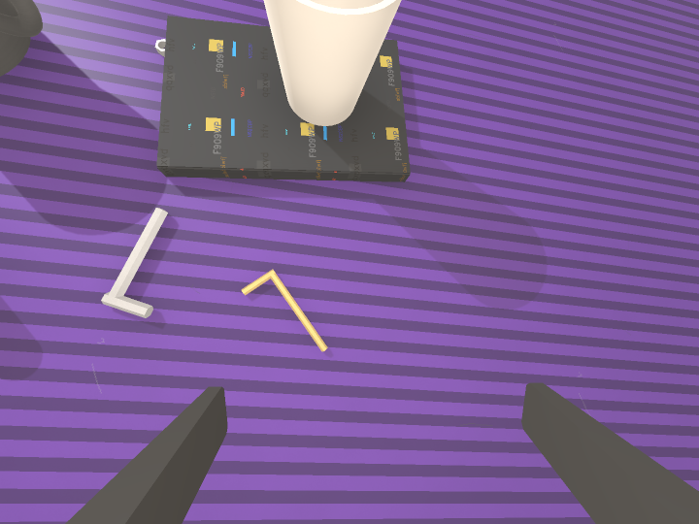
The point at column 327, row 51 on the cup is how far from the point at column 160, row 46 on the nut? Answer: 15.6 centimetres
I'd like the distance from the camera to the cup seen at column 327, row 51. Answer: 14 centimetres
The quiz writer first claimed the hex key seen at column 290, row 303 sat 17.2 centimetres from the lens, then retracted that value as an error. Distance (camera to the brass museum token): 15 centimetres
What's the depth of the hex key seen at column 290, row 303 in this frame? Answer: 18.9 centimetres
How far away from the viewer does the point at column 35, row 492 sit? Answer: 15.4 centimetres
